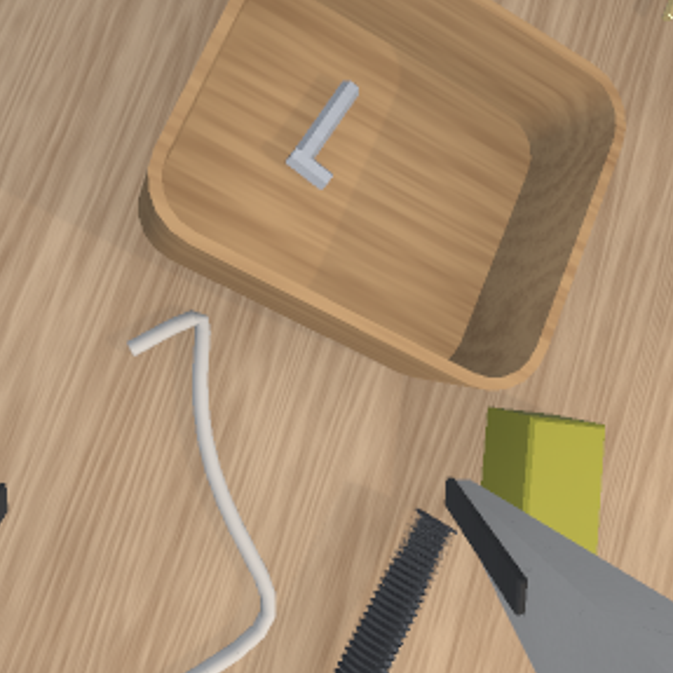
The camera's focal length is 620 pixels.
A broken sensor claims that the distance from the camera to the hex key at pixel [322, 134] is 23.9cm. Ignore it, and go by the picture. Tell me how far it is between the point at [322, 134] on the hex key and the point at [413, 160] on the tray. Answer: Around 4cm.
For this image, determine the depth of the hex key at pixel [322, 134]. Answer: Around 21.6cm.
